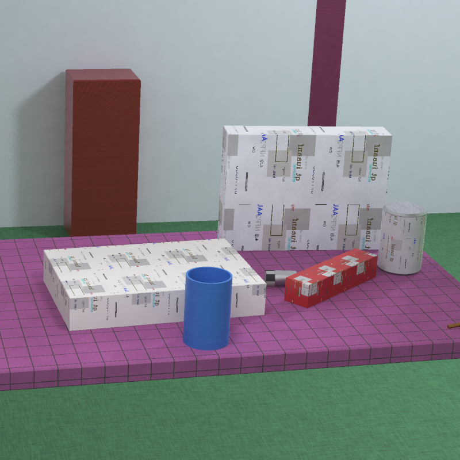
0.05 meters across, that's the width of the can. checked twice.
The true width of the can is 0.05 meters.
